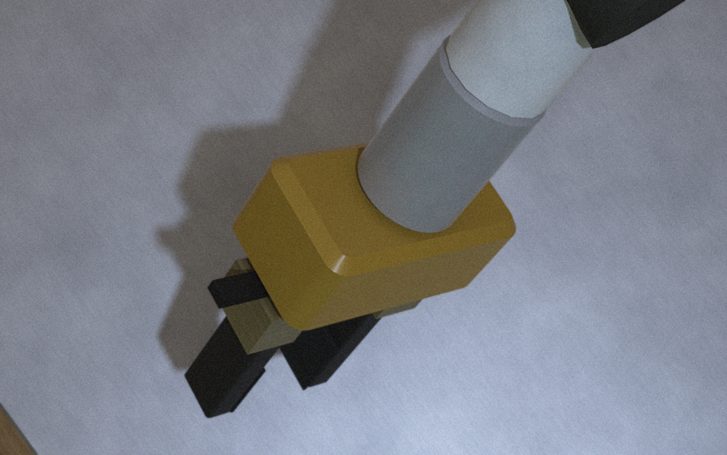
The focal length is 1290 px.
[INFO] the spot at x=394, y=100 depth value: 71.5 cm
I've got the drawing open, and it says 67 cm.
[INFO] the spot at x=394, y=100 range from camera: 67 cm
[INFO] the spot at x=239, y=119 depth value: 66.4 cm
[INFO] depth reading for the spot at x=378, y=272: 43.7 cm
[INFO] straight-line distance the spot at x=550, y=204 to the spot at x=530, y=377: 9 cm
